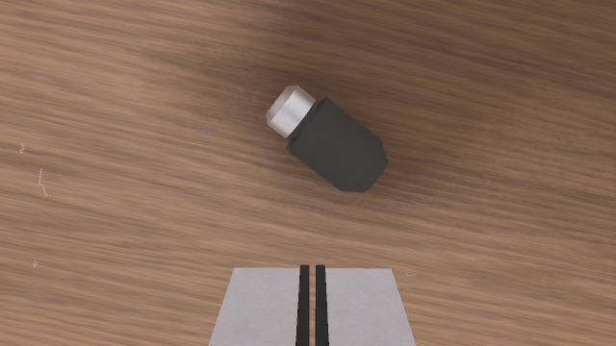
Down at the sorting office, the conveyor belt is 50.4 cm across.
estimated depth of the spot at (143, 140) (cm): 23.5
